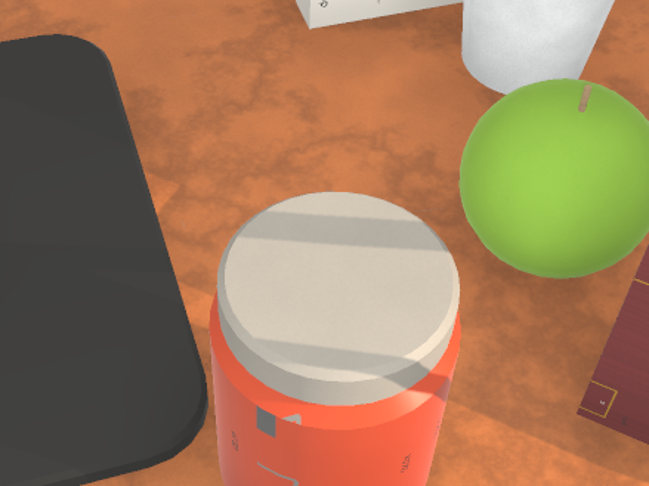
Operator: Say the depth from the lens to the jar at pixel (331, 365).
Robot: I'd estimate 259 mm.
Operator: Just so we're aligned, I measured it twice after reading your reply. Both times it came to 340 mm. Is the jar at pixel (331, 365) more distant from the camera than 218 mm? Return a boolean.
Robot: True
